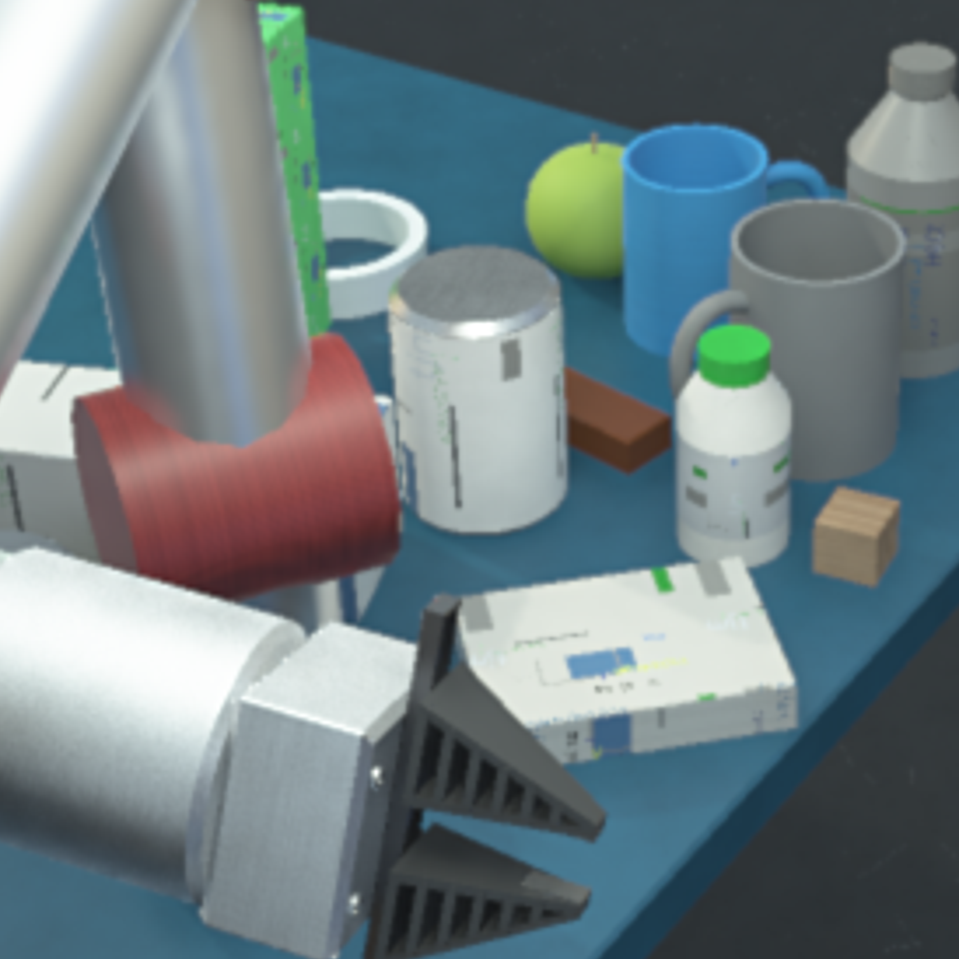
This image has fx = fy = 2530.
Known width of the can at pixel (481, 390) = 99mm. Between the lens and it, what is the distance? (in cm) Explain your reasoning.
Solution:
True size ≈ 9.9 cm (as stated)
Endpoints: (395, 396), (563, 385)
Apparent size = √((563 − 395)² + (396 − 385)²) = 168 px
Depth = focal length × true size / apparent size = 2530 × 9.9 / 168 = 149.1 cm
